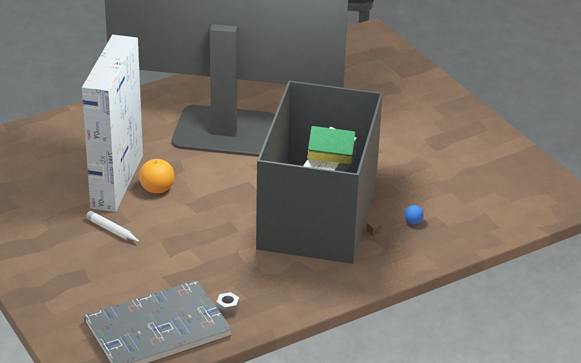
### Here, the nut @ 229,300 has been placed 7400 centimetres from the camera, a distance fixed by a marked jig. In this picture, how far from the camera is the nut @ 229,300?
7400 centimetres can't be right. It looks like about 283 centimetres.

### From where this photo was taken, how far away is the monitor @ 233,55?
about 315 centimetres

